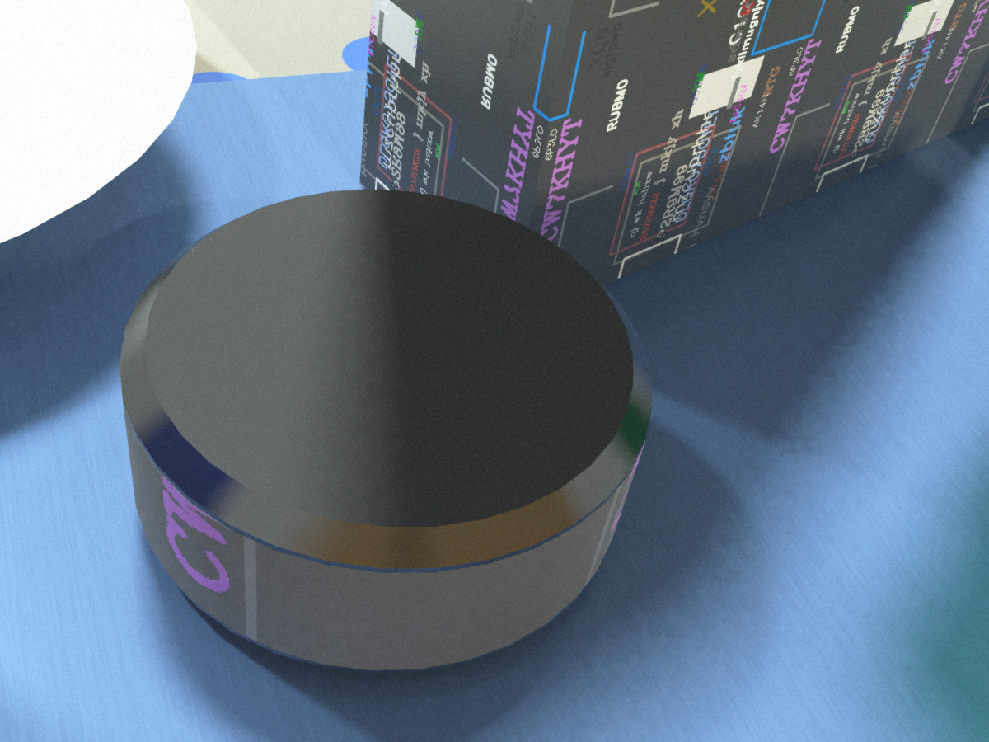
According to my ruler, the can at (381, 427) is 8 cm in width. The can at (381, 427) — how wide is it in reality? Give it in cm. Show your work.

Physical span ≈ 8.0 cm (given)
So the width is 8.0 cm.
